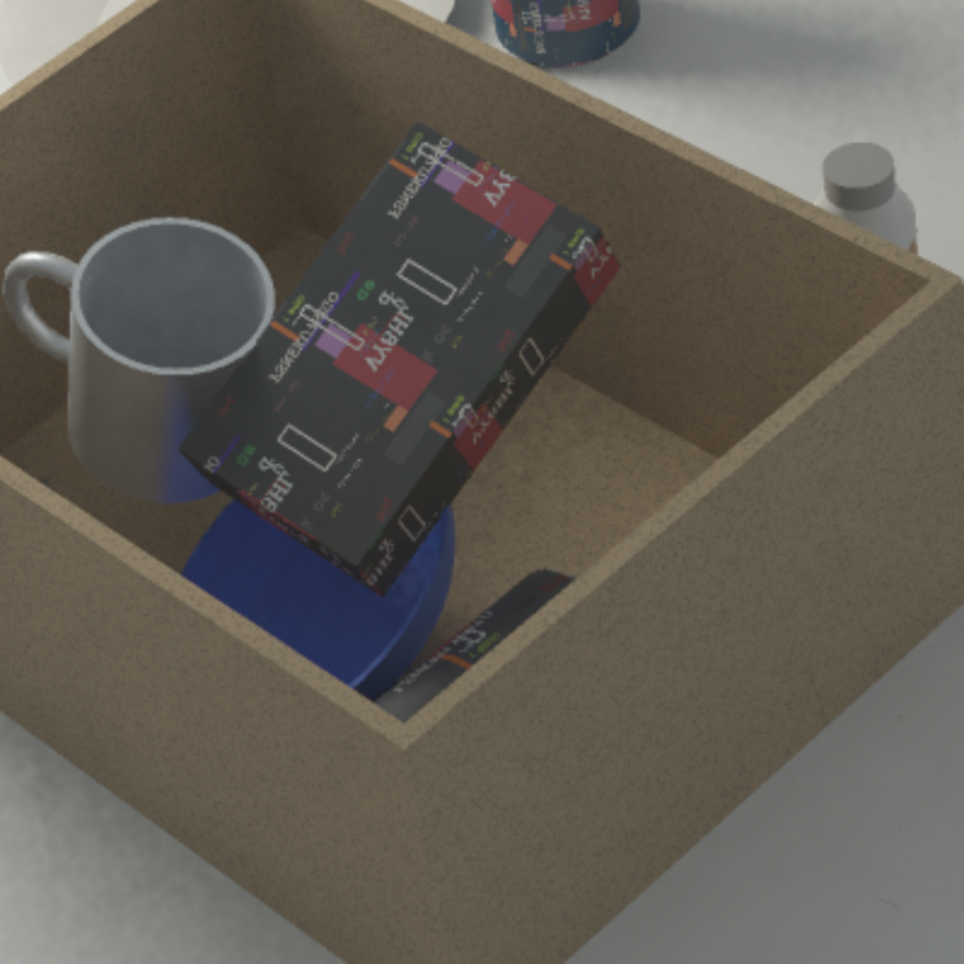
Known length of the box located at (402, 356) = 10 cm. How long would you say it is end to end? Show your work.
True span = 10.0 cm (given)
No estimate is needed, so the answer is 10.0 cm.
